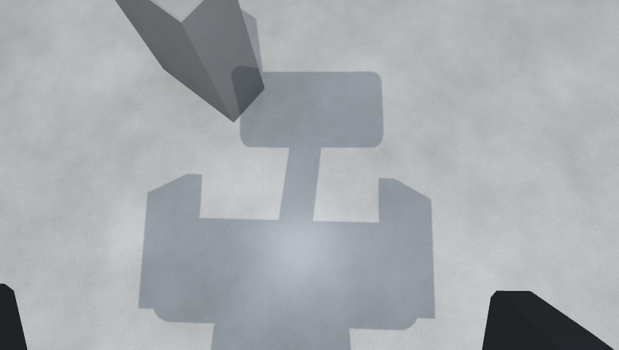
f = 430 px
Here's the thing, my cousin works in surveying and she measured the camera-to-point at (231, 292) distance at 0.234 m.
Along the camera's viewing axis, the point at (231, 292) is 0.234 m out.
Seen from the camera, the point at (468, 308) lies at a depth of 0.226 m.
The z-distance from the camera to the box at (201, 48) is 0.192 m.
